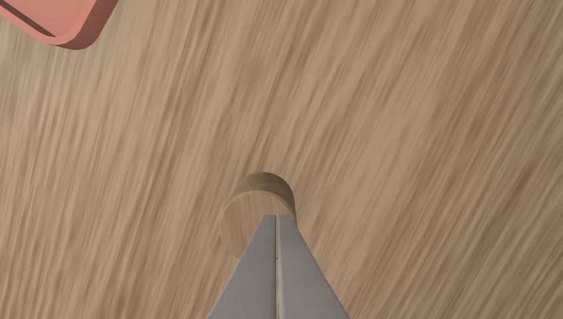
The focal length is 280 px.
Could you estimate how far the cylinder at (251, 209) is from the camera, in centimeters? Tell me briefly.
Maybe 14.6cm.
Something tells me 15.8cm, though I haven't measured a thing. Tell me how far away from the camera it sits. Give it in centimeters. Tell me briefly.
Approximately 14.6cm.
